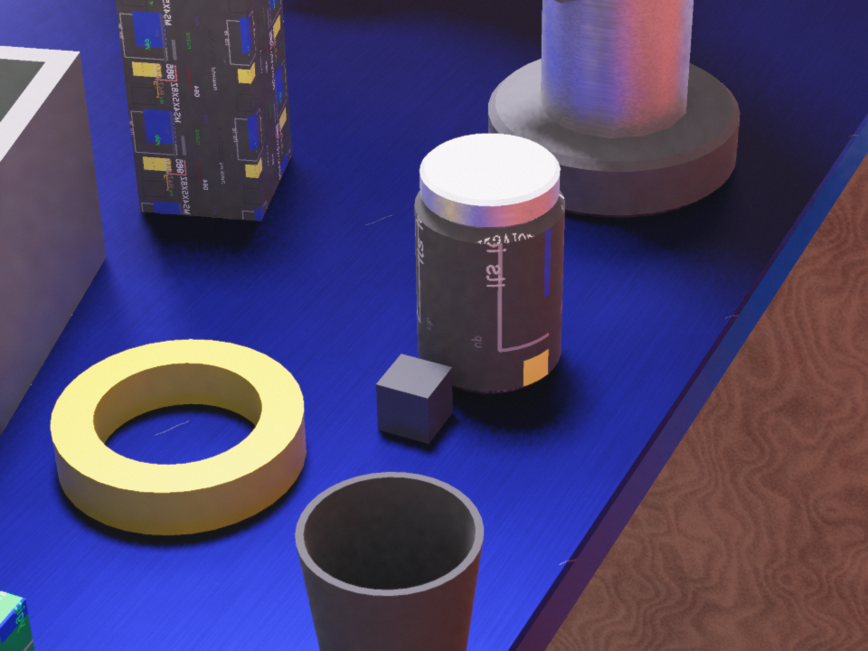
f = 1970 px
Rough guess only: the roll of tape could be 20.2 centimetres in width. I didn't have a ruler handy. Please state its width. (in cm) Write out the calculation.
Depth ≈ 87.1 cm
Edges: (55, 456), (304, 418)
Size in the image = √((304 - 55)² + (456 - 418)²) = 252 px
True size = depth · size in the image / focal length = 87.1 · 252 / 1970 = 11.1 cm
